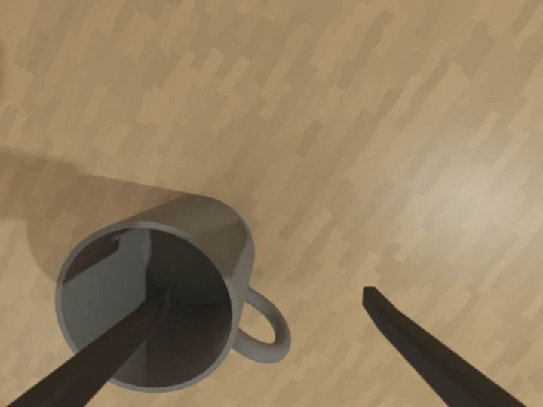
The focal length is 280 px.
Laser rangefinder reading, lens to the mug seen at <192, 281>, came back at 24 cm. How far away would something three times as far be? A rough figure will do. Going by the figure you gave, it's 72 cm.
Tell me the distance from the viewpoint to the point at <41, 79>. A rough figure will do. That's 22 cm.
